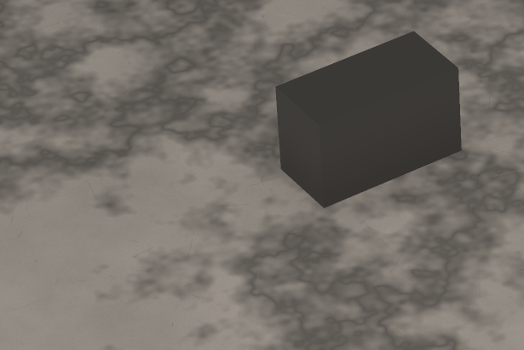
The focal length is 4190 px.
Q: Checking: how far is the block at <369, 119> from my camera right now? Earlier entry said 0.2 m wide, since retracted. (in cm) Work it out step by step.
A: Real size ~ 6.3 cm
Opposite edges: (345, 58), (393, 178)
Size in the image = sqrt((393 - 345)**2 + (178 - 58)**2) = 129 px
Distance from the camera = focal length * real size / size in the image = 4190 * 6.3 / 129 = 204.6 cm
